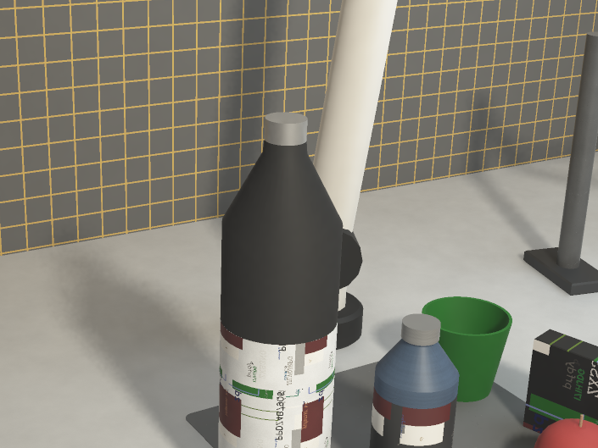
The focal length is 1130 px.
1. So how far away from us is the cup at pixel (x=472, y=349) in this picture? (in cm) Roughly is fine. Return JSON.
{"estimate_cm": 102}
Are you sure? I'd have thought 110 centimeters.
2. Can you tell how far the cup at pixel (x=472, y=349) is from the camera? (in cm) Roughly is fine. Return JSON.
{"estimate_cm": 102}
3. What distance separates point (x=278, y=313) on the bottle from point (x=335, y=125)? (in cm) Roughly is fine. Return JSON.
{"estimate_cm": 32}
